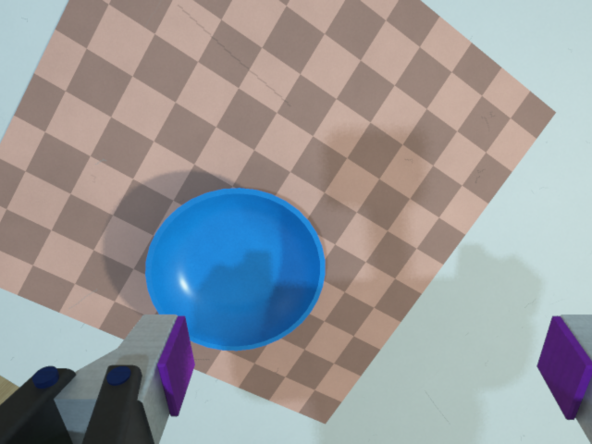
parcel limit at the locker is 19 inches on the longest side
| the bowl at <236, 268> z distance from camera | 10 inches |
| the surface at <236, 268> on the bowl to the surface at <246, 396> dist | 4 inches |
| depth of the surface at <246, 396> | 12 inches |
